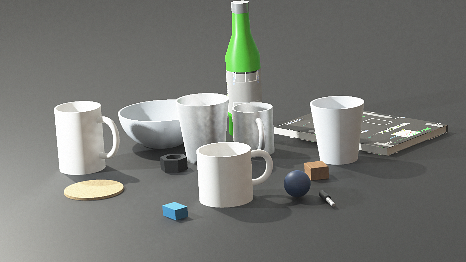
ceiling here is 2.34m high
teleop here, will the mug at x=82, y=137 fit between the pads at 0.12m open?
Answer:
Yes
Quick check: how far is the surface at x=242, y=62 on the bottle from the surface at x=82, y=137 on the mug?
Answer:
Around 0.32m
